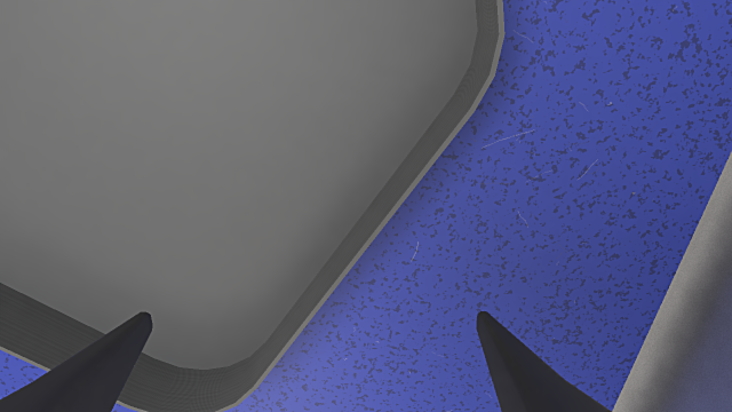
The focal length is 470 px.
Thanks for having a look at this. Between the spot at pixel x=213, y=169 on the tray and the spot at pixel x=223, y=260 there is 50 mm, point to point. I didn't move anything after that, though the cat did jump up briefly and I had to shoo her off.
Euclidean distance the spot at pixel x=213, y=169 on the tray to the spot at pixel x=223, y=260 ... 50 mm
